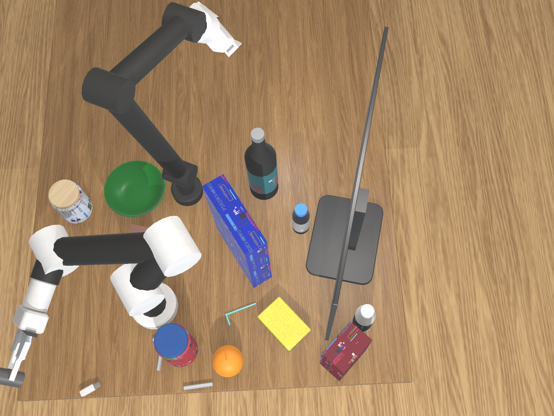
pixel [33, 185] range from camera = 273 centimeters
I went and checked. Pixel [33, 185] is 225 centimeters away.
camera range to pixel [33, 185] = 225 centimeters
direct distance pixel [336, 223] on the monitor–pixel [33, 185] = 132 centimeters
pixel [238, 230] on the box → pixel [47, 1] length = 184 centimeters
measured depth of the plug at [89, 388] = 126 centimeters
